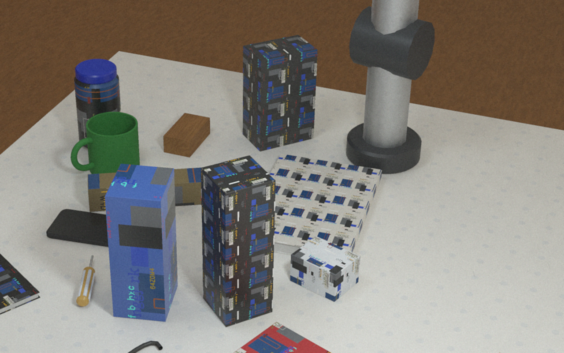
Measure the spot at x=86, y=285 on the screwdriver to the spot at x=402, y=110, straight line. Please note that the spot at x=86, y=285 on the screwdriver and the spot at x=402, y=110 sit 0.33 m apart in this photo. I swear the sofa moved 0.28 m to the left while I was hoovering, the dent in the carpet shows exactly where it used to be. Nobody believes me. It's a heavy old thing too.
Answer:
The straight-line distance between the spot at x=86, y=285 on the screwdriver and the spot at x=402, y=110 is 0.33 m.
